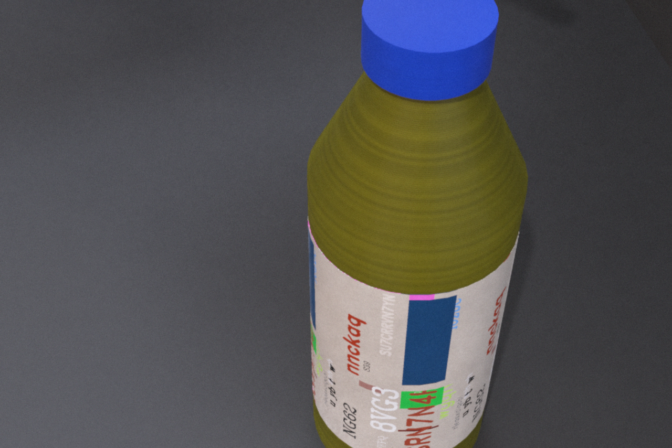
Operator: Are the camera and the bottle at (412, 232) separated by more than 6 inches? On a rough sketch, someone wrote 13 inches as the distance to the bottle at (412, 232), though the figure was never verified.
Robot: yep
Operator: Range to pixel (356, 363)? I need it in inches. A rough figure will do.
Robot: 11 inches
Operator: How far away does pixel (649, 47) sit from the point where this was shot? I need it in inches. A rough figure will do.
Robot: 19 inches
